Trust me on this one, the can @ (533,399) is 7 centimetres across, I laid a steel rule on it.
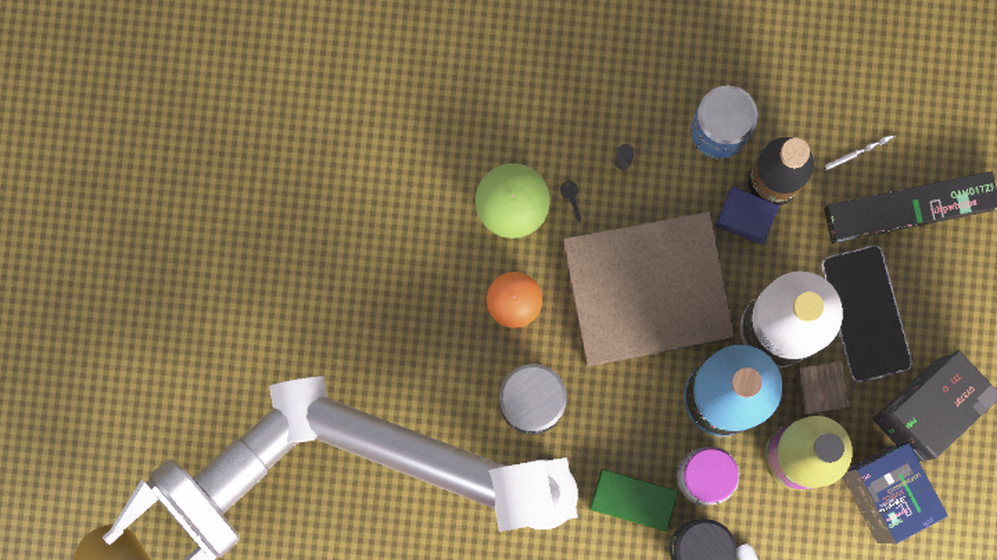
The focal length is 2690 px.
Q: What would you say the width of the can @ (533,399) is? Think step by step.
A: Physical size ≈ 7.0 cm (as stated)
No estimate is needed, so the answer is 7.0 cm.
